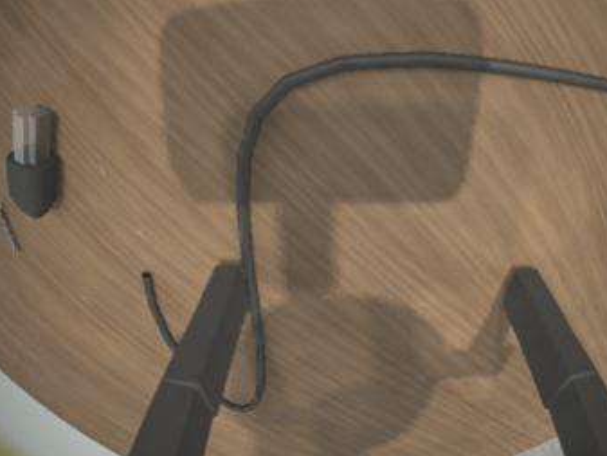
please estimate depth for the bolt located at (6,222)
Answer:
Roughly 0.108 meters from the viewpoint.
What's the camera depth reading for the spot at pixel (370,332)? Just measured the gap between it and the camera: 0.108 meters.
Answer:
Based on your figure, 0.108 meters.
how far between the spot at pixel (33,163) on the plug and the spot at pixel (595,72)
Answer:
I get 0.155 meters.
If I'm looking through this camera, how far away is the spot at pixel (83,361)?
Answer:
The camera is 0.157 meters from the spot at pixel (83,361).
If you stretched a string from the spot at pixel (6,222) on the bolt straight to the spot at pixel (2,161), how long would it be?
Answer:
It comes to 0.028 meters.
